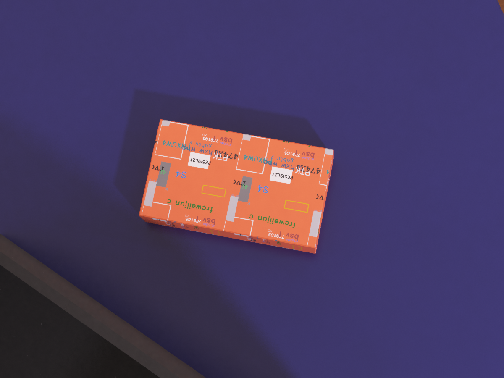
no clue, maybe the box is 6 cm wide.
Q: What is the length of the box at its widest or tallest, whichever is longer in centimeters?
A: 14.2 cm
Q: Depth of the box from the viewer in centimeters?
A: 85.6 cm
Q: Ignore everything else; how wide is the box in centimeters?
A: 8.3 cm
